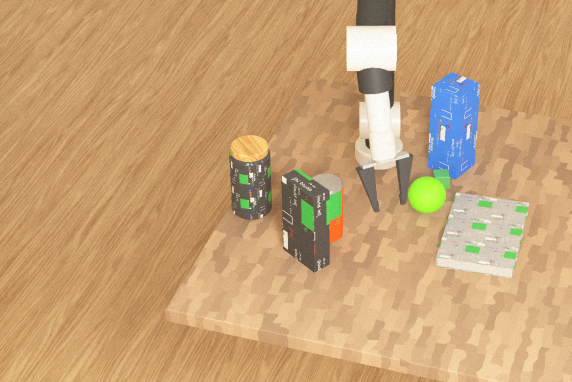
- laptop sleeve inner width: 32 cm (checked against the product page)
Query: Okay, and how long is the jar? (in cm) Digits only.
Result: 16
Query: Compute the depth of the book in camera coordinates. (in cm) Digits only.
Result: 272
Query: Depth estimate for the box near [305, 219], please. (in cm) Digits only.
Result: 262
